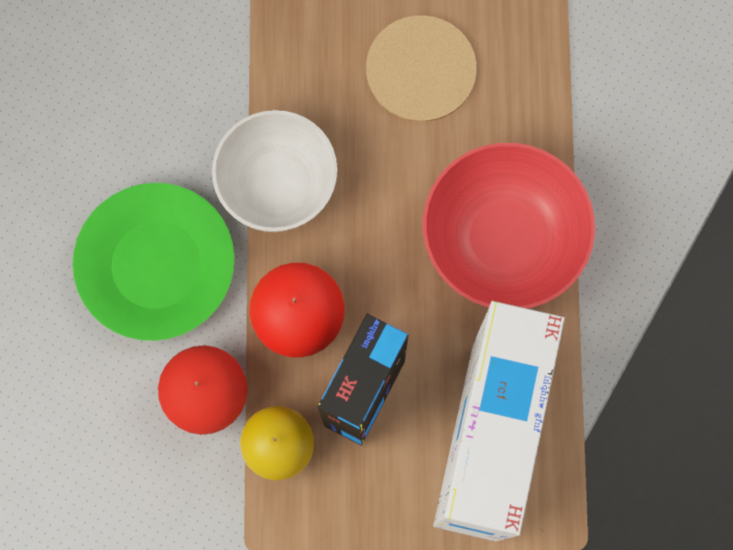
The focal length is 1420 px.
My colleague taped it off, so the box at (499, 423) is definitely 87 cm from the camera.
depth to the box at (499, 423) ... 87 cm
